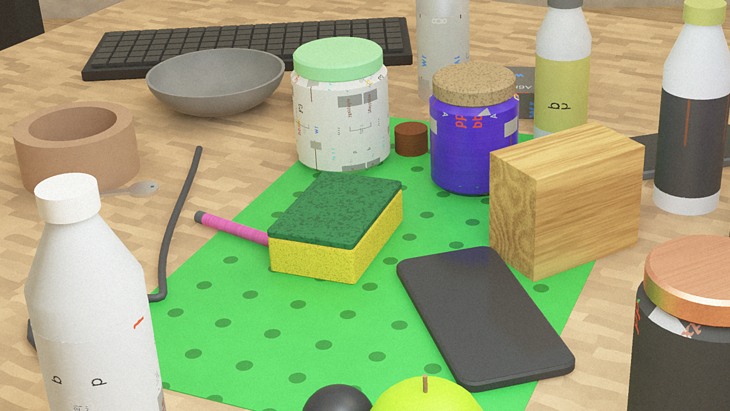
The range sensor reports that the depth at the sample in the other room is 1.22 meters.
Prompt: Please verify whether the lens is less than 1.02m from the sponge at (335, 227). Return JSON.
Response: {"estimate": true}

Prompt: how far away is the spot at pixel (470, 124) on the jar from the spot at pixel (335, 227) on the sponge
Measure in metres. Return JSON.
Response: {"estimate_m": 0.15}

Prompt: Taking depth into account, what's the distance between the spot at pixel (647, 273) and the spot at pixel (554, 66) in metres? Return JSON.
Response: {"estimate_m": 0.438}

